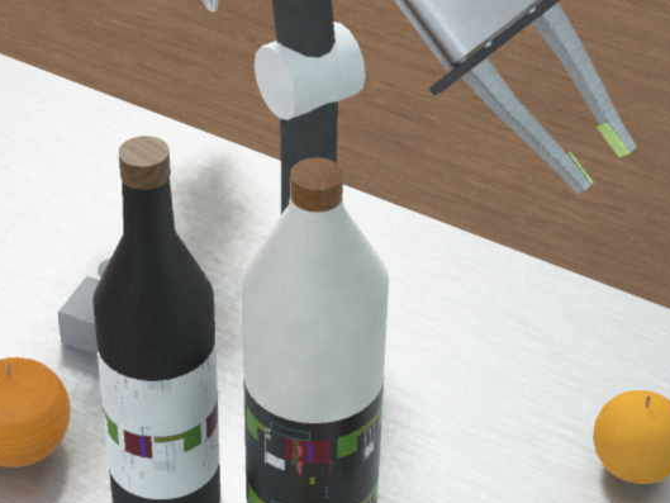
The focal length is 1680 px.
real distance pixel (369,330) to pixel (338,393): 4.6 cm.
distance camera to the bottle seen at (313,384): 99.4 cm.
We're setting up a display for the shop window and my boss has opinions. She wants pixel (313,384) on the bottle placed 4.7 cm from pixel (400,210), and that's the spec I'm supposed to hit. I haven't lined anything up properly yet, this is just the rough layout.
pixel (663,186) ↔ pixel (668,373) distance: 141.5 cm.
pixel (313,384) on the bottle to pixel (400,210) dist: 44.5 cm.
